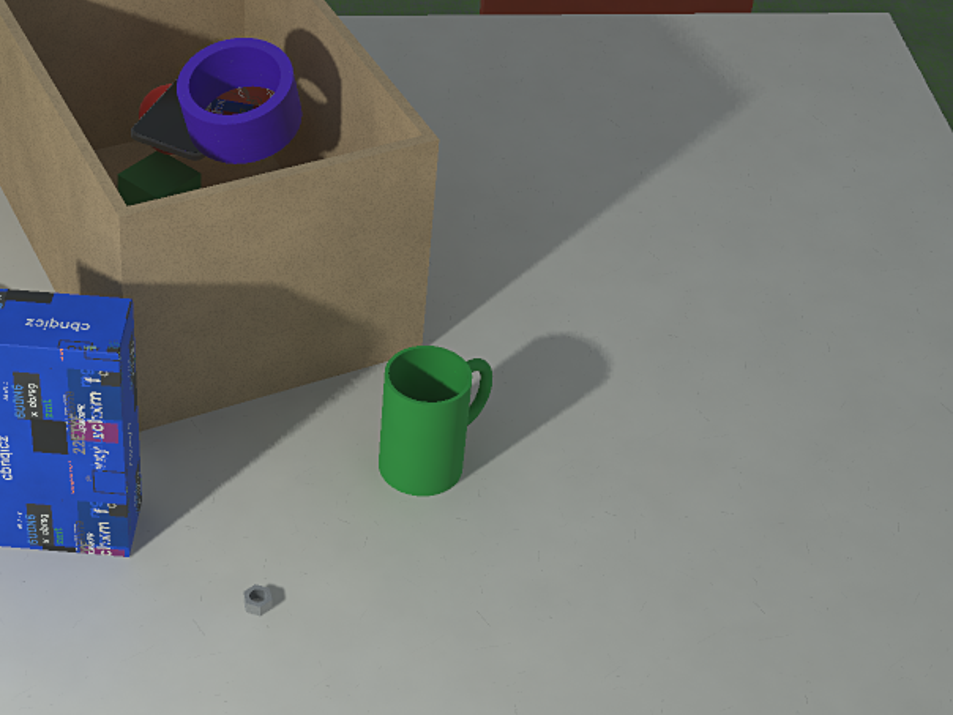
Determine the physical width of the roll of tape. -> For the roll of tape, the width is 0.09 m.
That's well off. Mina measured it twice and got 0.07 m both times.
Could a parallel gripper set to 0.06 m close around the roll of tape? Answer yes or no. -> No.
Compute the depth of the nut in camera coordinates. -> The camera sees the nut at a depth of 1.05 m.
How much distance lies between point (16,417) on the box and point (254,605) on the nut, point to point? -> In the real scene, point (16,417) on the box and point (254,605) on the nut are separated by 0.17 m, point to point.
